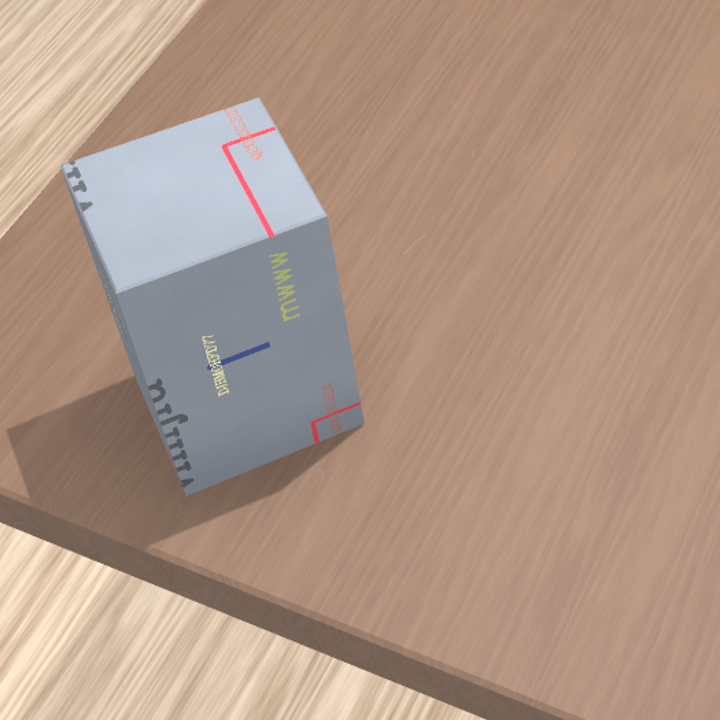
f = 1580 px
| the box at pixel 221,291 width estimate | 8 cm |
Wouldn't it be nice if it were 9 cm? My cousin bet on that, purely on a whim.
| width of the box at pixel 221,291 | 8 cm |
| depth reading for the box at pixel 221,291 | 53 cm |
